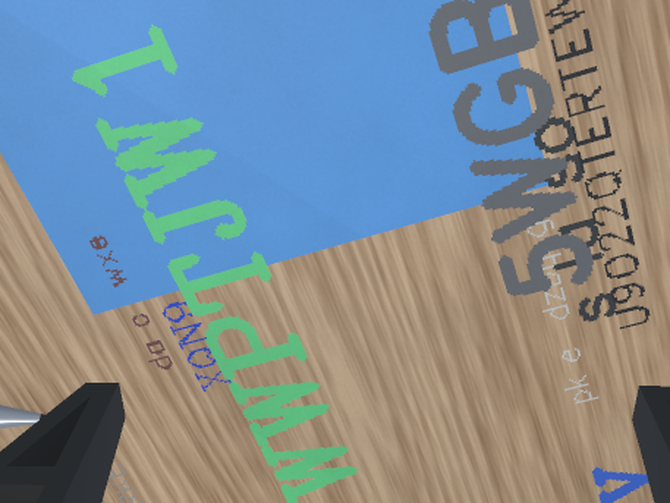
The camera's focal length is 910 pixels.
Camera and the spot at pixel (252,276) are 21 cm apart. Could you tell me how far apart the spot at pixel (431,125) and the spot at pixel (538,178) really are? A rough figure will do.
approximately 3 cm
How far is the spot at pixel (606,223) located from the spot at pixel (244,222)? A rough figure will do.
approximately 8 cm
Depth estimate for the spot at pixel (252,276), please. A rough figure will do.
21 cm
